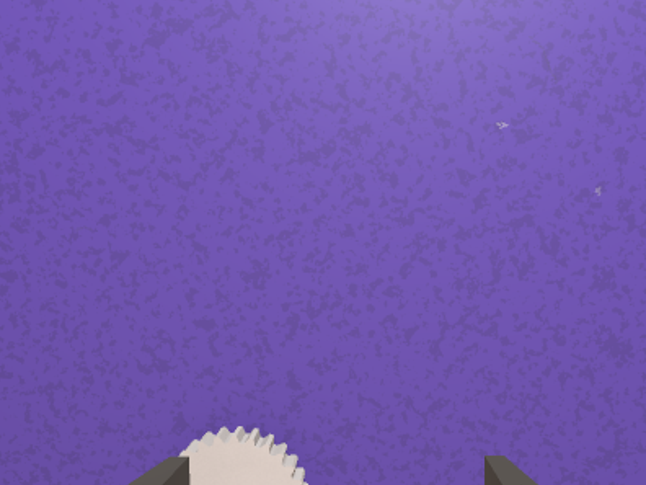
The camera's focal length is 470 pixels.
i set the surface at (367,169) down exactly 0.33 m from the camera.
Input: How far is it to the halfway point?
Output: 0.165 m
